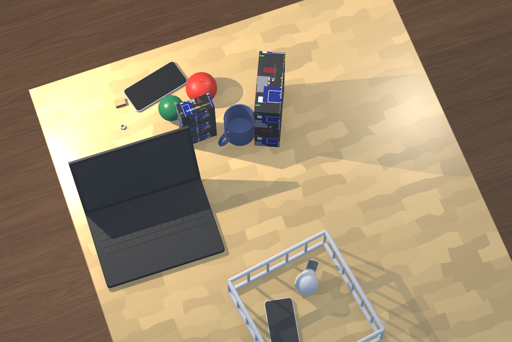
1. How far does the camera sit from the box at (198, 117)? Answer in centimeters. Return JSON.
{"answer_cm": 335}
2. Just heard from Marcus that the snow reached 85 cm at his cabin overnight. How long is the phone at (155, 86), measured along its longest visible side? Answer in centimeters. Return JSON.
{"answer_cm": 16}
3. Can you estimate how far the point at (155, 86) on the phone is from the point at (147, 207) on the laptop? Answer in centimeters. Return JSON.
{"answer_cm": 33}
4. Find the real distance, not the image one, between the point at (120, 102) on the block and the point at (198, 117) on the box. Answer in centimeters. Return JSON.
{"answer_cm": 27}
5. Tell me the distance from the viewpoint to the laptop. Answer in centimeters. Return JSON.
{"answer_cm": 341}
